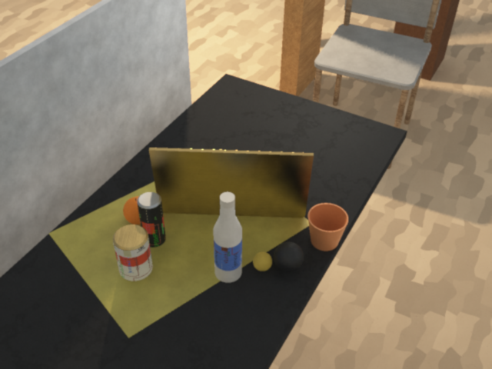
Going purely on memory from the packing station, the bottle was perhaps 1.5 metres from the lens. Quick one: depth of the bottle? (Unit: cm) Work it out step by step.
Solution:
Real size ~ 5.7 cm
Endpoints: (214, 237), (241, 237)
Apparent size = 241 - 214 = 27 px
Focal length ~ 590 px
Distance = focal length * real size / apparent size = 590 * 5.7 / 27 = 124.6 cm
